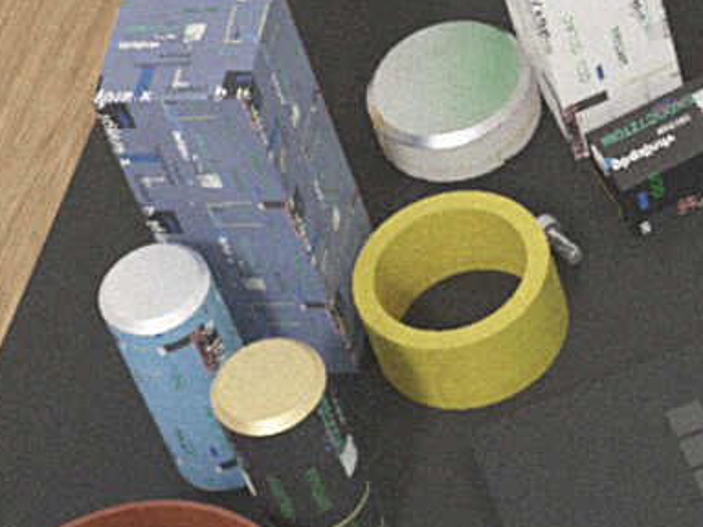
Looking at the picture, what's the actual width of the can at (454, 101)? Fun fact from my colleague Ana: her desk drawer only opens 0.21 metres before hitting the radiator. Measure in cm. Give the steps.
Depth ≈ 169.1 cm
Edge pixels: (374, 128), (533, 75)
Apparent size = sqrt((533 - 374)^2 + (128 - 75)^2) = 168 px
Focal length ≈ 3350 px
Physical size = depth * apparent size / focal length = 169.1 * 168 / 3350 = 8.5 cm
